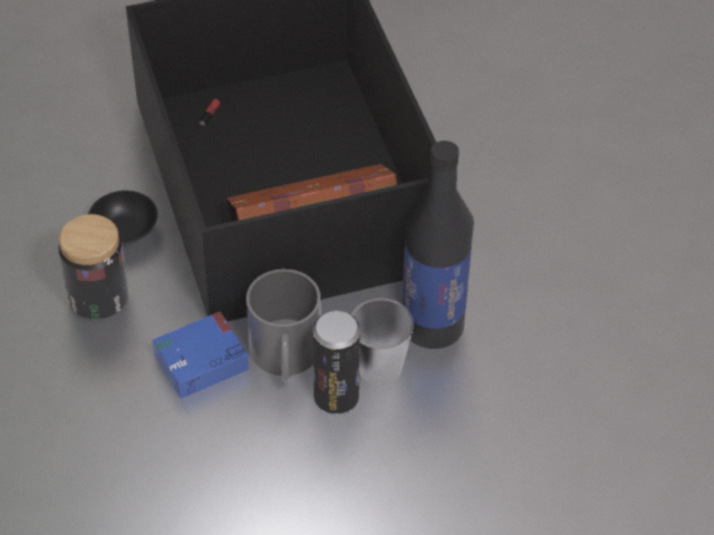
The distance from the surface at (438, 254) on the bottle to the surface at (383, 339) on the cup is 0.16 metres.
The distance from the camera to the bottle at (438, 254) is 1.92 metres.
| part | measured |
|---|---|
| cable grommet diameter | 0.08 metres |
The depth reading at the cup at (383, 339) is 2.04 metres.
